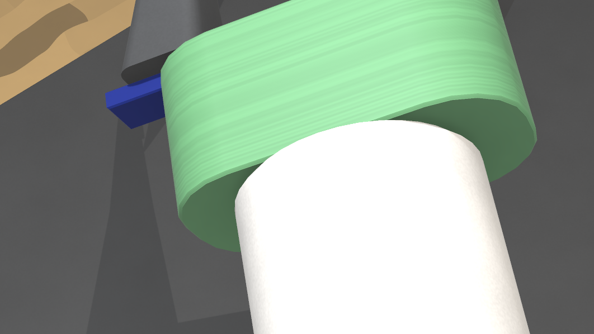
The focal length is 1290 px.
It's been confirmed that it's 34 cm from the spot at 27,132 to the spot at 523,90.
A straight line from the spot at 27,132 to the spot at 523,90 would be 34 cm long.
